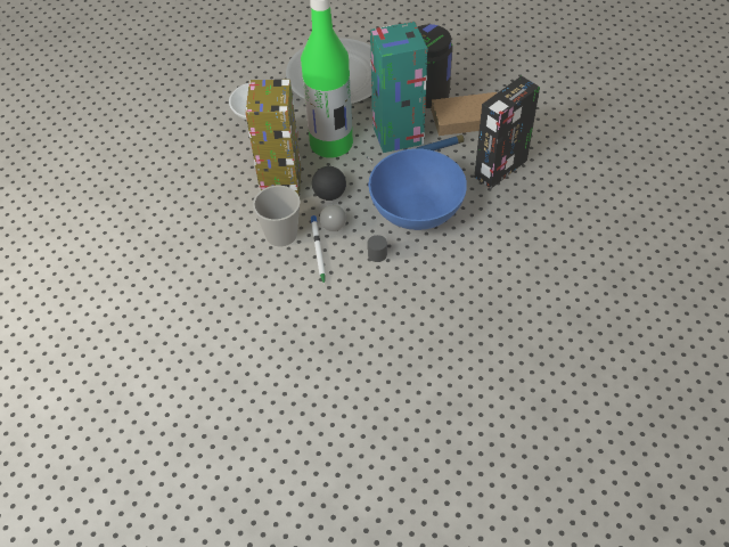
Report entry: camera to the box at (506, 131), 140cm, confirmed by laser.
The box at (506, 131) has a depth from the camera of 140cm.
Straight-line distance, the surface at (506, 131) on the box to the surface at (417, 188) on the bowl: 18cm.
